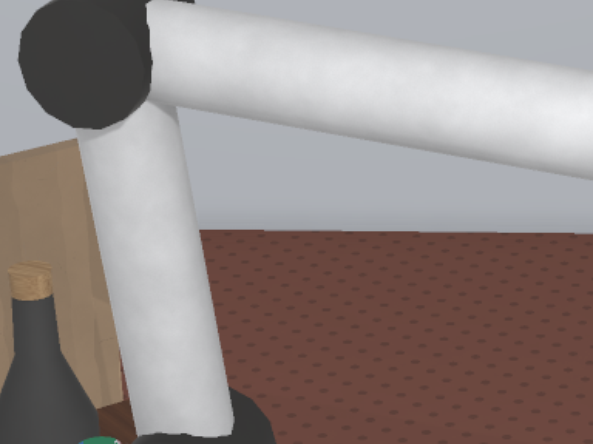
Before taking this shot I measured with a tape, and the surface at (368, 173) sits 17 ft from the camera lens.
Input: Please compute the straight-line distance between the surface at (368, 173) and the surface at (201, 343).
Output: Straight line: 9.7 ft.
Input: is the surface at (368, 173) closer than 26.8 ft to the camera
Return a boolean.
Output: true
